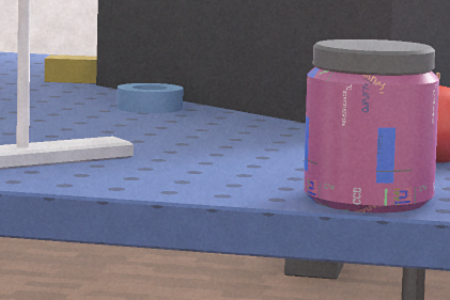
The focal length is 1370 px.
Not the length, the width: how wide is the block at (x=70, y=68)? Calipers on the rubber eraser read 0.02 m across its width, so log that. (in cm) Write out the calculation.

Depth ~ 139.1 cm
Edges: (69, 82), (70, 56)
Size in pixels = sqrt((70 - 69)**2 + (82 - 56)**2) = 26 px
Real size = depth * size in pixels / focal length = 139.1 * 26 / 1370 = 2.6 cm
